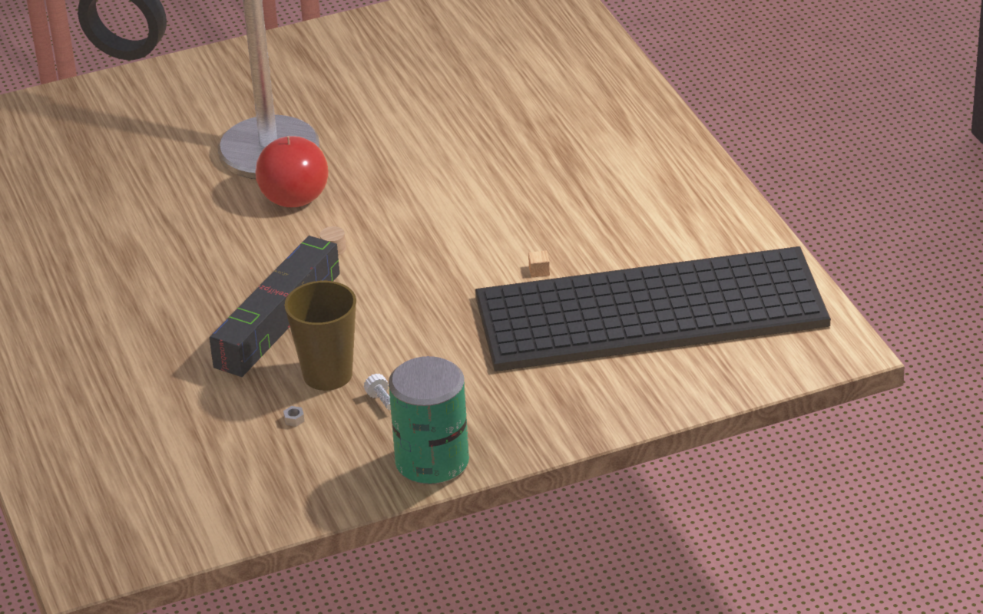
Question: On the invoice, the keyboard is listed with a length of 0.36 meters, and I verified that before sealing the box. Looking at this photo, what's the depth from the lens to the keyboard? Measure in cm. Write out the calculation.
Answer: Real size ≈ 36.0 cm, as given
Edge pixels: (483, 330), (816, 285)
Size in pixels = √((816 - 483)² + (330 - 285)²) = 336 px
Focal length ≈ 2750 px
Depth = focal length · real size / size in pixels = 2750 · 36.0 / 336 = 294.6 cm
